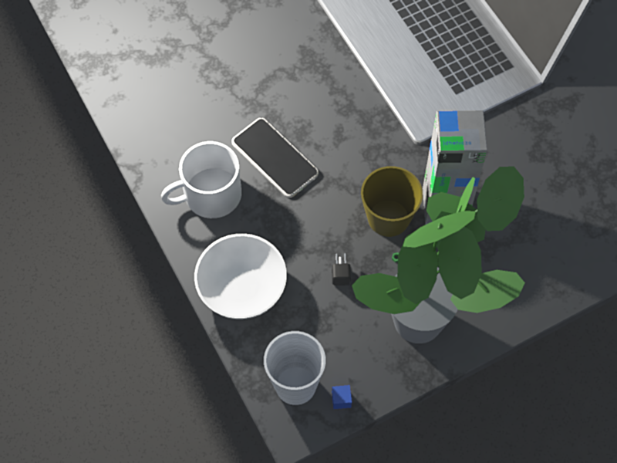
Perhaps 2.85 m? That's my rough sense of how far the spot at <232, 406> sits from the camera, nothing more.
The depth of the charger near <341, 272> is 1.74 m.
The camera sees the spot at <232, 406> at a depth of 2.39 m.
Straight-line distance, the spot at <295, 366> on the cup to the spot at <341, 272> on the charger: 0.16 m.
